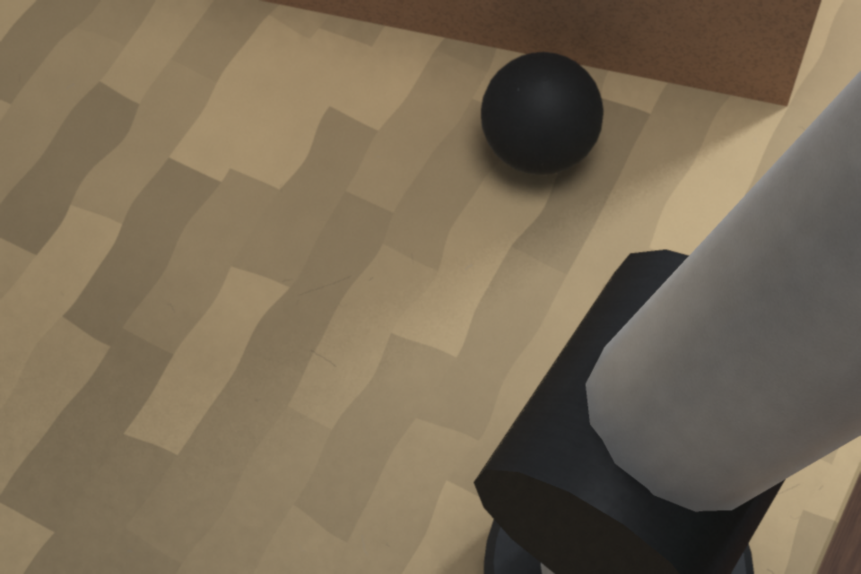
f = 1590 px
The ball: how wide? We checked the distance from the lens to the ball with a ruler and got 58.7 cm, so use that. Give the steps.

Distance = 58.7 cm (given)
Endpoints: (481, 113), (603, 113)
Size in pixels = 603 - 481 = 122 px
Actual size = distance * size in pixels / focal length = 58.7 * 122 / 1590 = 4.5 cm
